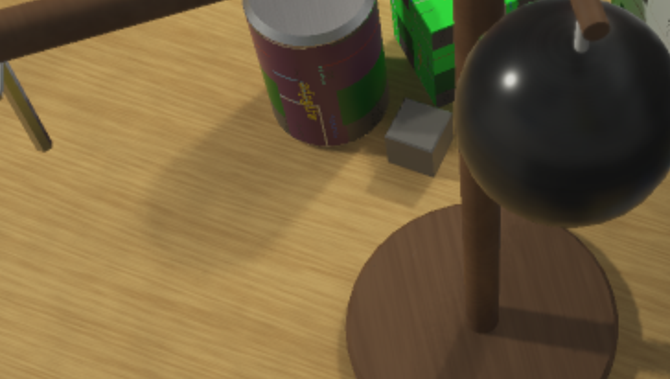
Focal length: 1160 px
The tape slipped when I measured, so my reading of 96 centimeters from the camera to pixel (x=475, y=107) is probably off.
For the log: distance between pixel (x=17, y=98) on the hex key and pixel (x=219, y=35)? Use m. About 0.432 metres
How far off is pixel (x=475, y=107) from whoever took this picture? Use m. About 0.267 metres
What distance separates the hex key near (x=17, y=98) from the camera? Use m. About 0.357 metres
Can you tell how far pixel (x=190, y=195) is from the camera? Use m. About 0.724 metres
